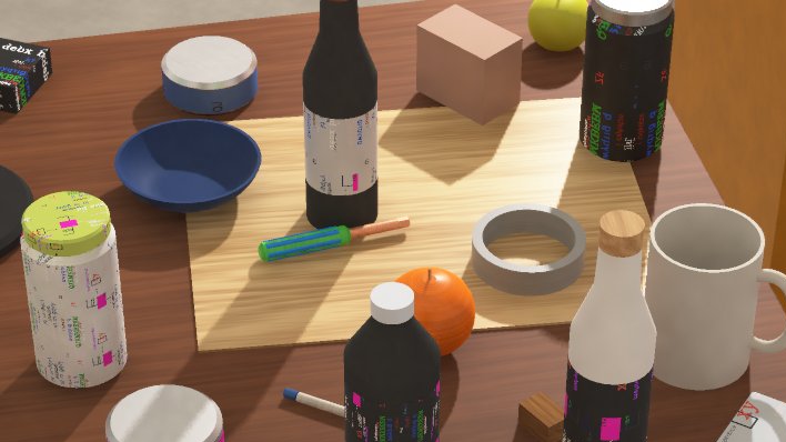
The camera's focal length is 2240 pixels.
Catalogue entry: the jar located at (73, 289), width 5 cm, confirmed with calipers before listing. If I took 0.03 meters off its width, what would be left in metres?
0.02
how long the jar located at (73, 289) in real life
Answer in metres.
0.11
